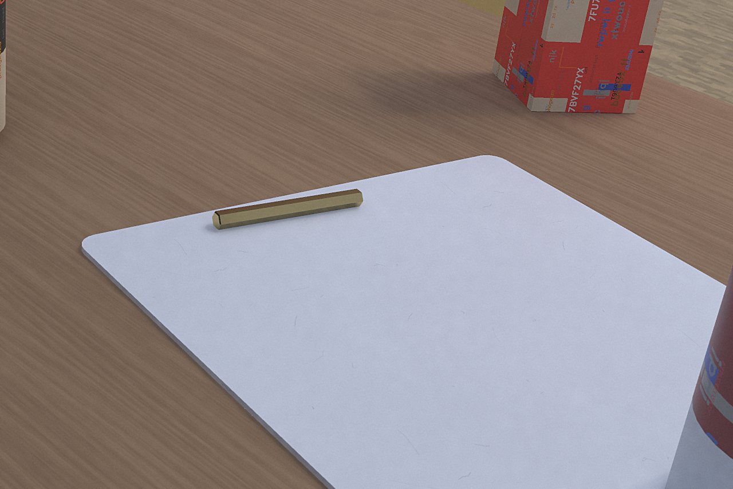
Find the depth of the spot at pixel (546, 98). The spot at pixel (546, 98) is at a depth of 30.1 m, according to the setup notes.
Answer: That 30.1 m doesn't fit this picture. I'd estimate 30.1 inches.
